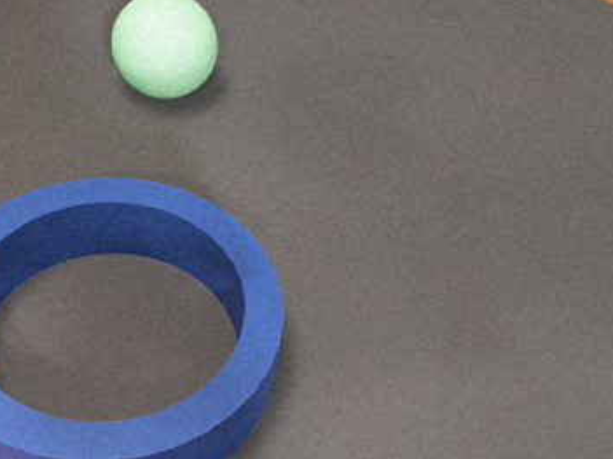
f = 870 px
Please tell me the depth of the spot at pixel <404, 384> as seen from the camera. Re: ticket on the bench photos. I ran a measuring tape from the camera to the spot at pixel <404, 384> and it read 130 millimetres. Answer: 130 millimetres
